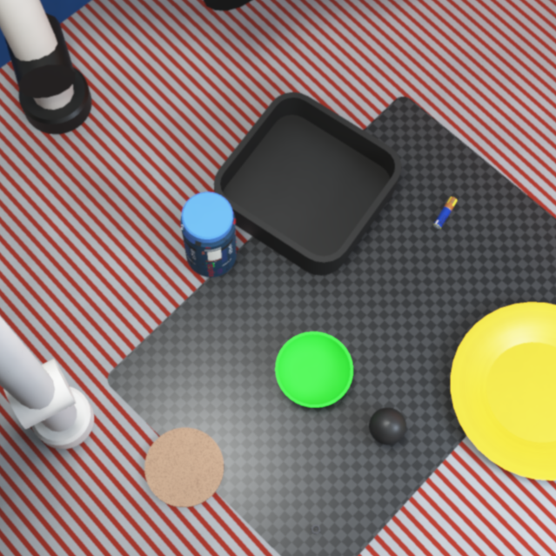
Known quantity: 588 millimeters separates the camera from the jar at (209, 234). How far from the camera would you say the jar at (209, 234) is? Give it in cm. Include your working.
Distance from the camera ≈ 58.8 cm (your figure)
Answer: 58.8 cm
